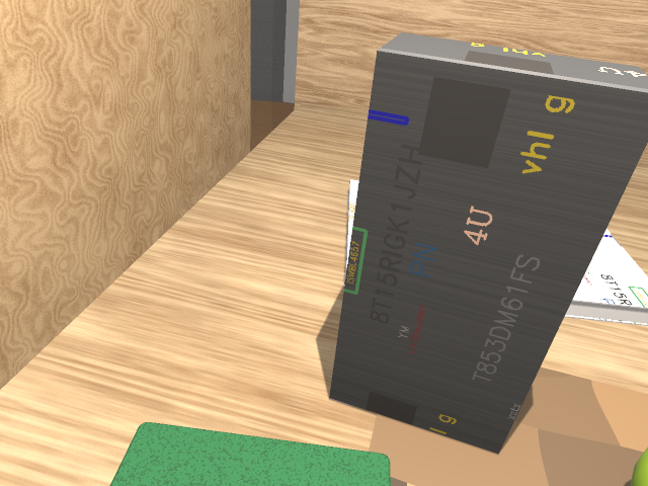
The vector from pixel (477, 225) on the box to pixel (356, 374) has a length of 4 inches.
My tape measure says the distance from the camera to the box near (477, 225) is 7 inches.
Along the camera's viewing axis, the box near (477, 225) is 7 inches out.
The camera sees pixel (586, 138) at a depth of 6 inches.
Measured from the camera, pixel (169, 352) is 11 inches away.
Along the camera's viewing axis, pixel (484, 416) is 9 inches out.
